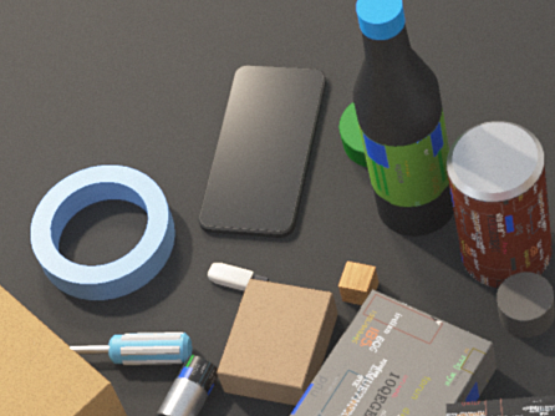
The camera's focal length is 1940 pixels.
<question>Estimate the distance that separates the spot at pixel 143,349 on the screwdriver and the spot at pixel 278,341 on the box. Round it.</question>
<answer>10 cm</answer>
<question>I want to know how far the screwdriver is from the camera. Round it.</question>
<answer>140 cm</answer>
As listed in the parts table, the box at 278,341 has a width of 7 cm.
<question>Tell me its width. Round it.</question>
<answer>7 cm</answer>
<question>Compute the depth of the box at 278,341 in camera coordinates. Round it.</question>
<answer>142 cm</answer>
